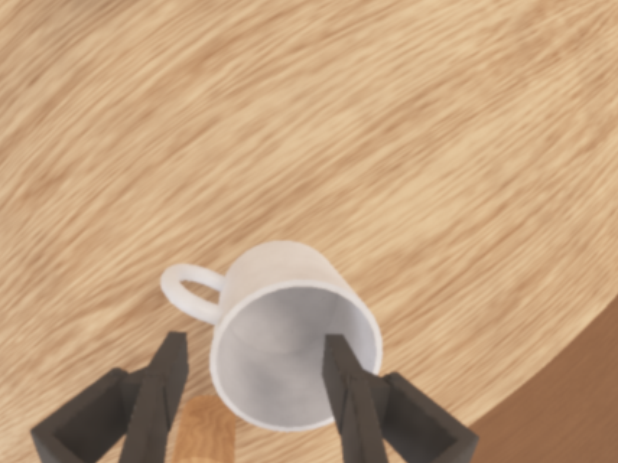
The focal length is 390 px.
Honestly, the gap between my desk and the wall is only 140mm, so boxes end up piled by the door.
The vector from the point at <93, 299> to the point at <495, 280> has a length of 319mm.
